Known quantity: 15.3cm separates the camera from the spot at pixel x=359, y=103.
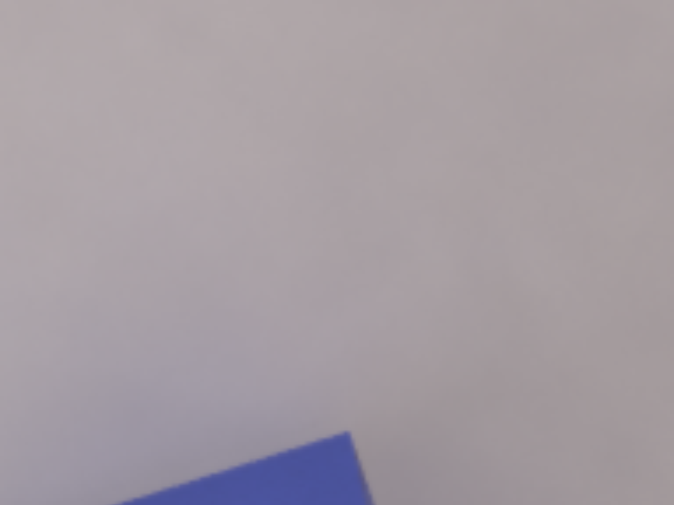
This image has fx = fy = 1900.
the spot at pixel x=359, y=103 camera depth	15.3cm
